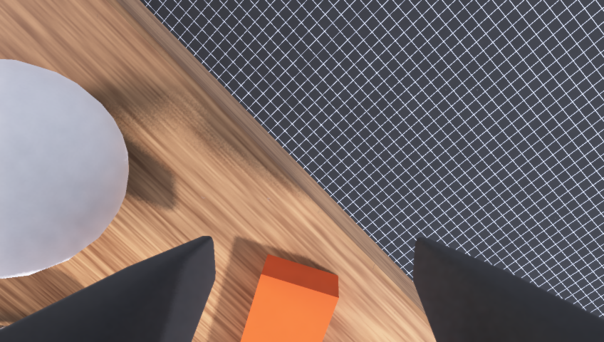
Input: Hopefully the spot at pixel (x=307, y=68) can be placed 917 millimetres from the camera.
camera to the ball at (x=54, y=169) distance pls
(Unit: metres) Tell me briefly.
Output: I'd say 0.094 metres.
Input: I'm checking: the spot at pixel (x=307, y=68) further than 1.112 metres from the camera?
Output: no
